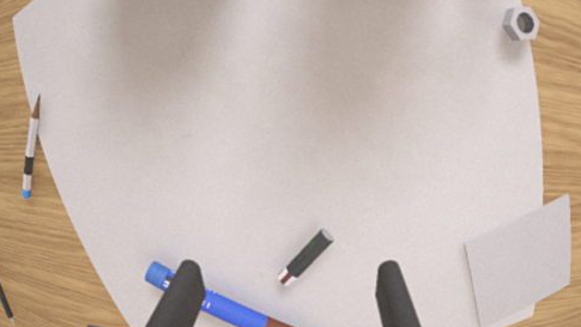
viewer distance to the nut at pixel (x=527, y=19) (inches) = 5.8
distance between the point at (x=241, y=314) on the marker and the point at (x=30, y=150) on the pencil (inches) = 7.7
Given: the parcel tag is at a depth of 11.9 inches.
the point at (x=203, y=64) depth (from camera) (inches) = 7
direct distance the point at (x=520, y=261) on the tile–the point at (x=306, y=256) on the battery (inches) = 6.1
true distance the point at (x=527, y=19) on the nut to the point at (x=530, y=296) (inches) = 8
